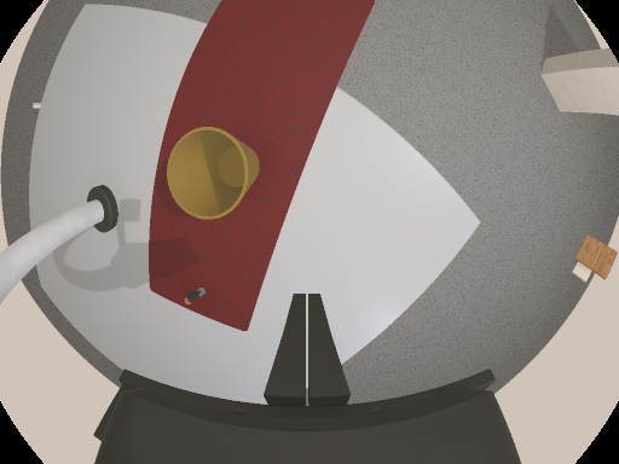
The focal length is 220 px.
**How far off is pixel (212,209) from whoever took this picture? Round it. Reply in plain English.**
In camera coordinates, pixel (212,209) has a depth of 21 cm.

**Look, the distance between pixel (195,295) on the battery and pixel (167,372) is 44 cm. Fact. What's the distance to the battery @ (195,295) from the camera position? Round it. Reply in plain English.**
Relative to the camera, the battery @ (195,295) sits at a depth of 35 cm.

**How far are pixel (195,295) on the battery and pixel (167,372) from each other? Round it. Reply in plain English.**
As the crow flies, pixel (195,295) on the battery to pixel (167,372) is 44 cm.

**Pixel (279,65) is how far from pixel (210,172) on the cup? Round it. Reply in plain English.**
Taking depth into account, pixel (210,172) on the cup and pixel (279,65) are 18 cm apart.

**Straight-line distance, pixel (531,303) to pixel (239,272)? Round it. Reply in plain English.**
The direct distance between pixel (531,303) and pixel (239,272) works out to 272 cm.

